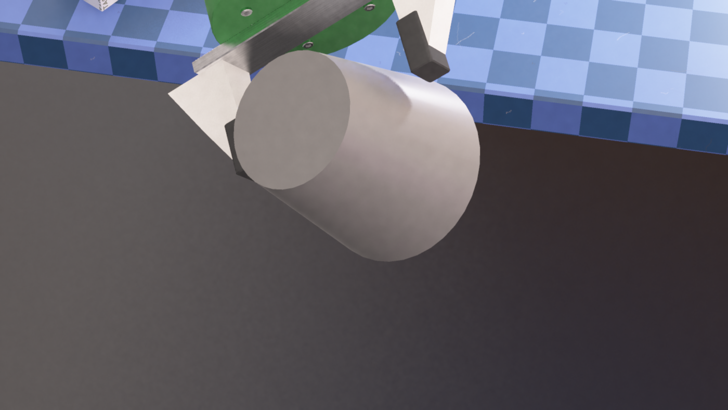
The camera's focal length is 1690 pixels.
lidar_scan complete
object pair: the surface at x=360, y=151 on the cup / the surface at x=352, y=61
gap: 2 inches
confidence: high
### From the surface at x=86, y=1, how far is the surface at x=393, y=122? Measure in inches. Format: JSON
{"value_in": 22.1}

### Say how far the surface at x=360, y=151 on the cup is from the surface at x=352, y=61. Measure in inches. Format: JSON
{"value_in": 2}

